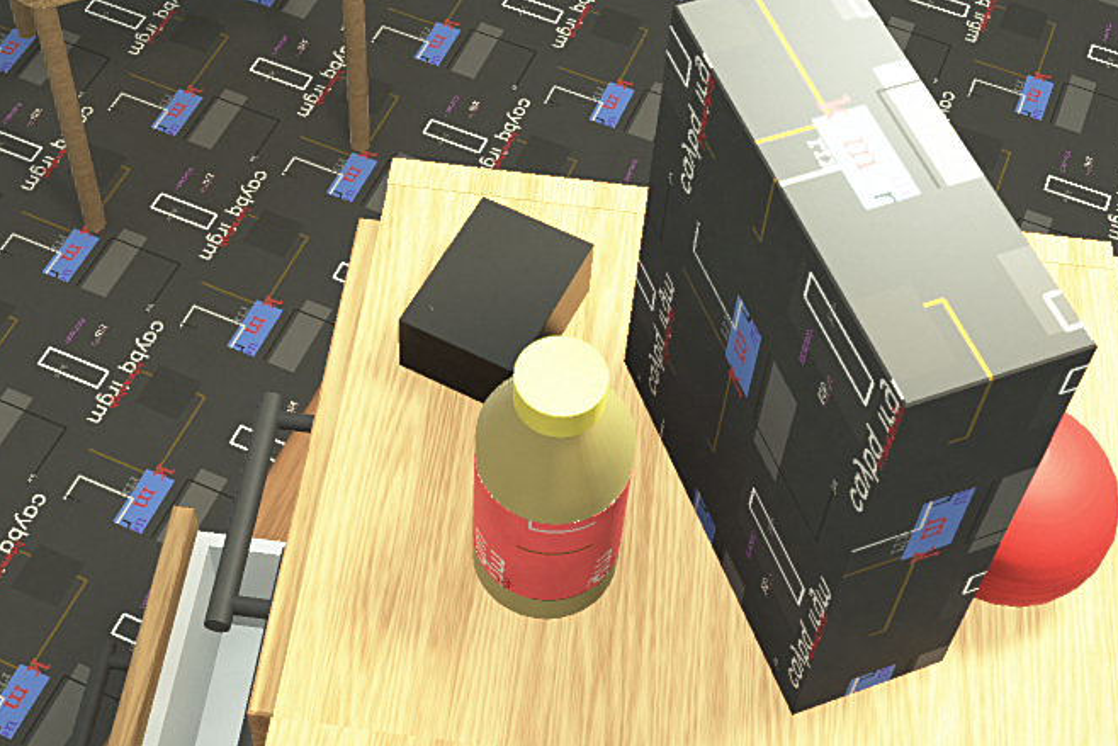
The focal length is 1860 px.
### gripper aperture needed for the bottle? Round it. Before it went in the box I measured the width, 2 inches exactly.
2 inches

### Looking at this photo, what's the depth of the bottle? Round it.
23 inches

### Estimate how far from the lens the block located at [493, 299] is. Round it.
28 inches

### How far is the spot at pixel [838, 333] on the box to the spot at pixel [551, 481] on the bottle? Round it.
5 inches

